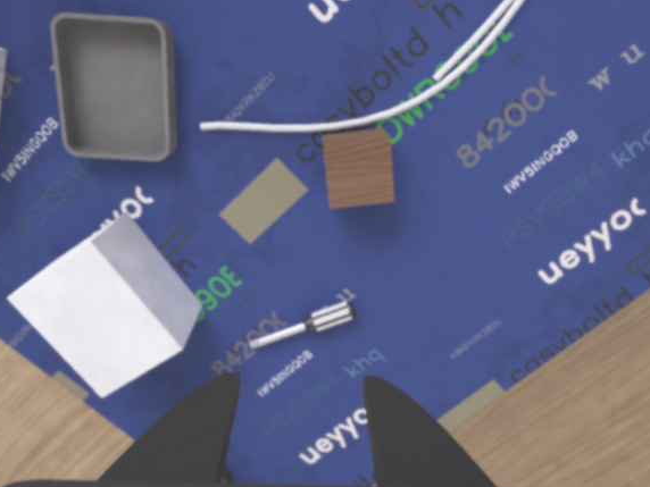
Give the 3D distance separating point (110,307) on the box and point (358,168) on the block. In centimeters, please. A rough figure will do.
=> 21 centimeters
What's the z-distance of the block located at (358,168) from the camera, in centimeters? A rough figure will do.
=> 38 centimeters
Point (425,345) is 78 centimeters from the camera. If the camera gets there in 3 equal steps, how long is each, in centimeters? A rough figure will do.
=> 26 centimeters
